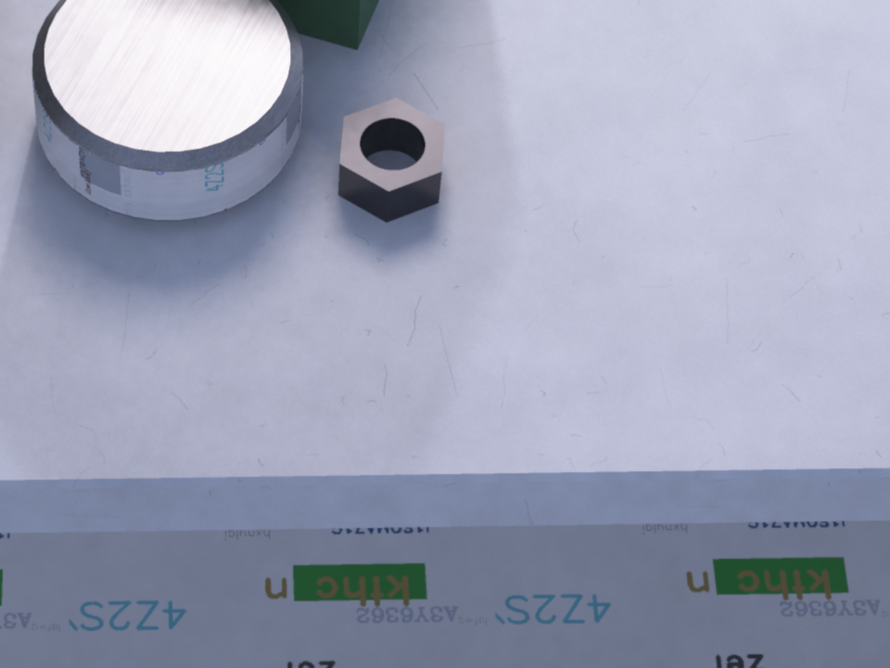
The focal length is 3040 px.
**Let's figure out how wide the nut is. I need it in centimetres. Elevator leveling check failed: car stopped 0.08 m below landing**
3.2

